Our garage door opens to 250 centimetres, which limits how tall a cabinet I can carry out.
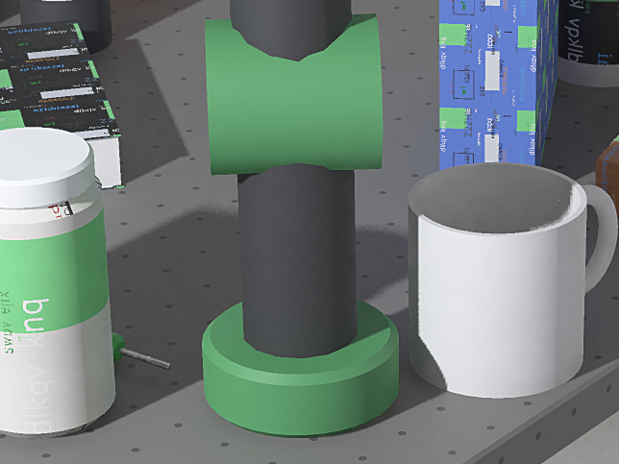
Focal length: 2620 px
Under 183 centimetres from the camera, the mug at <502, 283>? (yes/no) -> Yes
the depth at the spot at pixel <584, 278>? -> 131 centimetres
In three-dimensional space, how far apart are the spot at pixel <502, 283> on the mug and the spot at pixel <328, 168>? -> 11 centimetres
